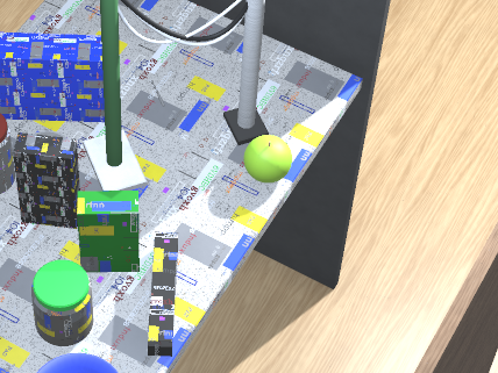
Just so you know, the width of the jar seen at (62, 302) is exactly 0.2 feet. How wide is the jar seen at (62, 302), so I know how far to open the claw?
0.2 feet

